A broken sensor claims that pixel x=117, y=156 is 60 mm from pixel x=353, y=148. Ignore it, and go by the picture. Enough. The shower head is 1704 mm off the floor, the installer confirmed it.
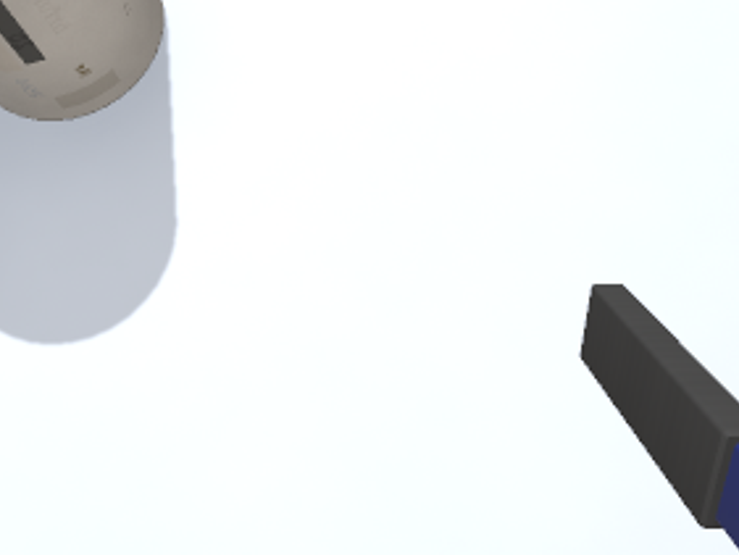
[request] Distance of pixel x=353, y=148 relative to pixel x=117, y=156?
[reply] In the real scene, pixel x=117, y=156 and pixel x=353, y=148 are separated by 82 mm, point to point.
